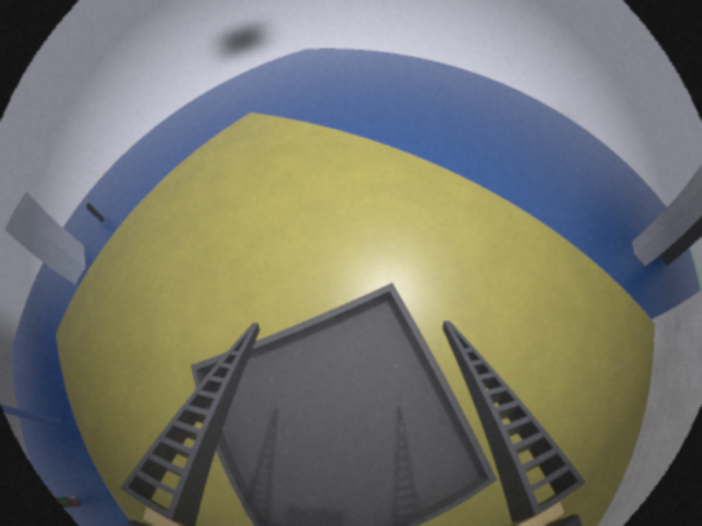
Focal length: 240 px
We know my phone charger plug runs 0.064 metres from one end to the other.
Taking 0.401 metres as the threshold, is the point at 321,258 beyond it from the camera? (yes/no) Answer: No
